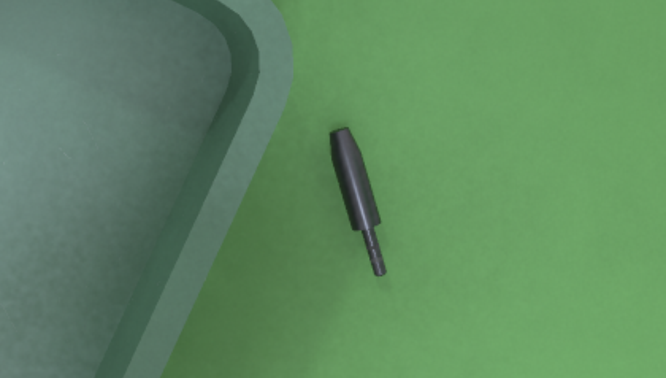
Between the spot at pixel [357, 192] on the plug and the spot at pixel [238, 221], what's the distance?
Estimated: 32 mm.
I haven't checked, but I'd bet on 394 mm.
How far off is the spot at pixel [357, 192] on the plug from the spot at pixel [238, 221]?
That's roughly 32 mm.
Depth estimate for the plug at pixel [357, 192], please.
It's about 249 mm away.
